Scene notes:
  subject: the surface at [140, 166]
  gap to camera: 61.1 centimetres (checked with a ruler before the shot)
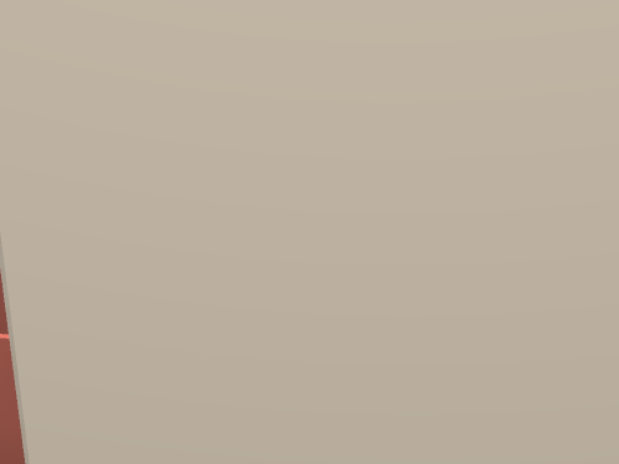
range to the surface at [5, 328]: 127.7 centimetres.
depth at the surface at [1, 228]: 63 centimetres.
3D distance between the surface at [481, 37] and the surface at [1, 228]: 17 centimetres.
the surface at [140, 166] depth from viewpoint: 61.1 centimetres.
